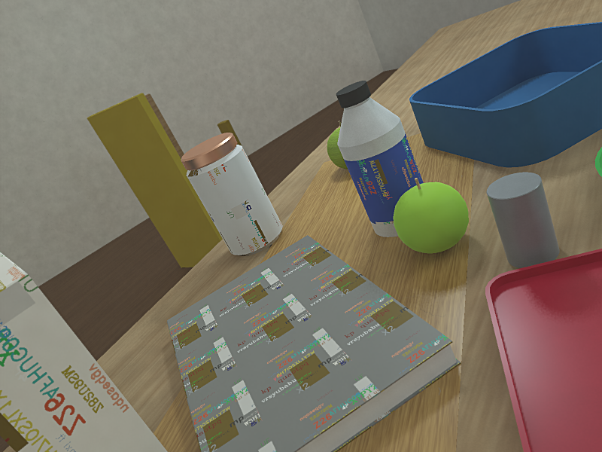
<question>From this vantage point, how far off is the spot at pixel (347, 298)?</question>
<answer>15.8 in</answer>
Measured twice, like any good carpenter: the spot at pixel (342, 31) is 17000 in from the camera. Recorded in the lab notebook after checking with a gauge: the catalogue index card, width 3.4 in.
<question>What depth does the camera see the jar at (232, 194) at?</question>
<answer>22.3 in</answer>
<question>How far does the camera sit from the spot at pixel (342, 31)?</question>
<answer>That 17000 in doesn't fit this picture. I'd estimate 179.9 in.</answer>
